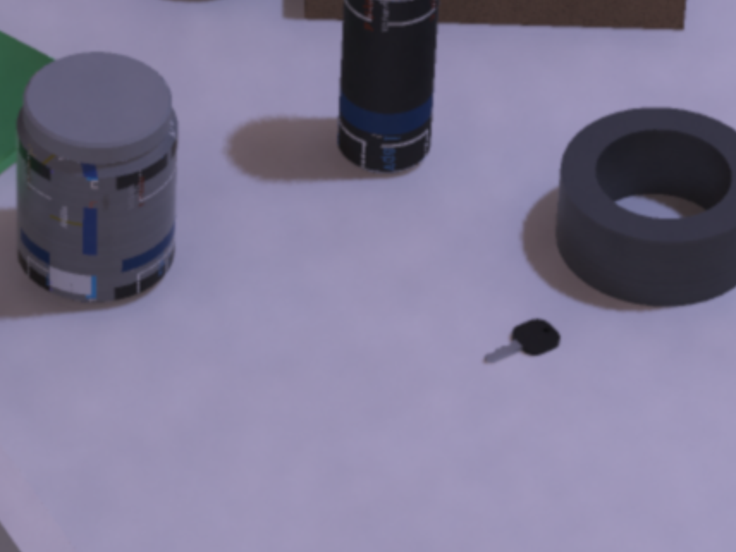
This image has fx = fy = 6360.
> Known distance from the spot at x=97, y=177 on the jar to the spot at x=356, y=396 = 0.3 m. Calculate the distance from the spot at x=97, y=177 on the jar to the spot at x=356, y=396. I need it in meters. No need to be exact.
0.3
